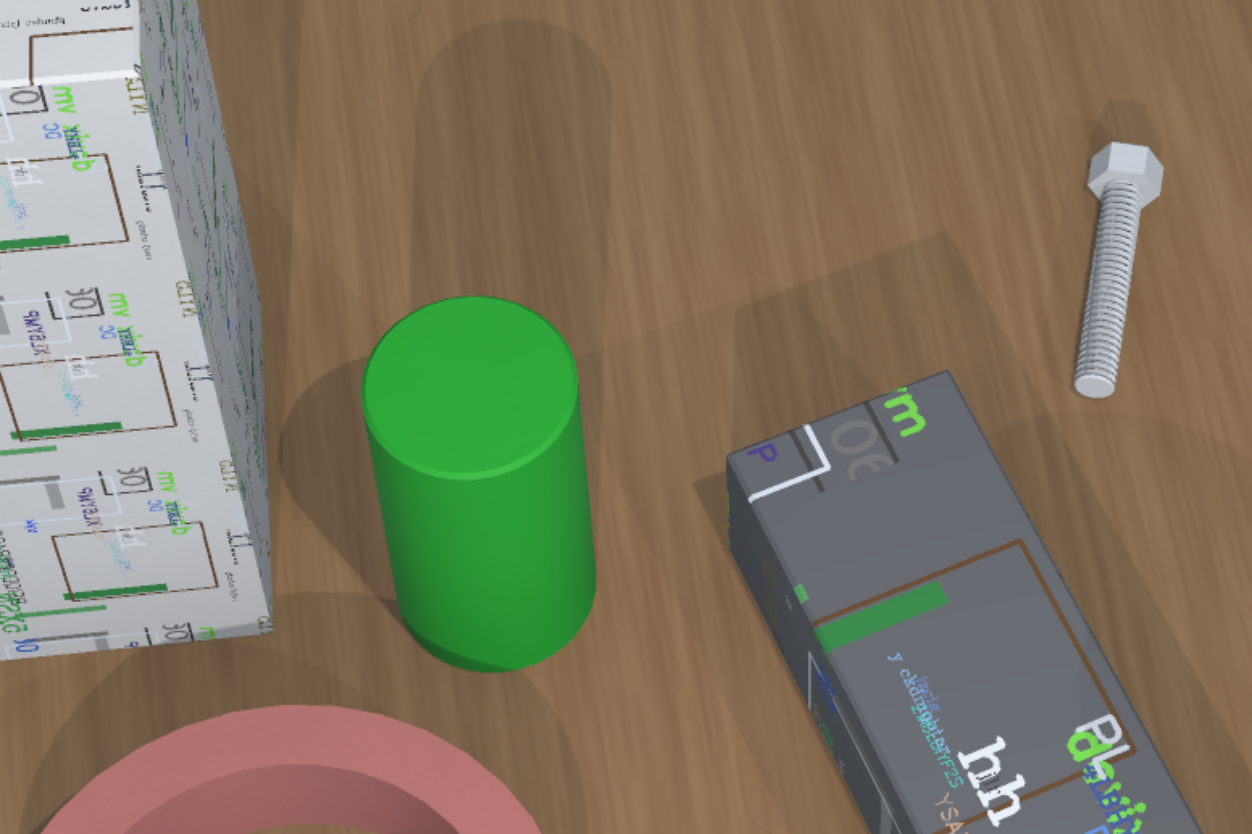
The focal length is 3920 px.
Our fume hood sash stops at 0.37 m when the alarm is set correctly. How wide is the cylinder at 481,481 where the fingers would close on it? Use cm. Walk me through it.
Distance from the camera ≈ 67.5 cm
Opposite edges: (379, 501), (585, 466)
Apparent size = √((585 - 379)² + (501 - 466)²) = 209 px
True size = distance from the camera × apparent size / focal length = 67.5 × 209 / 3920 = 3.6 cm
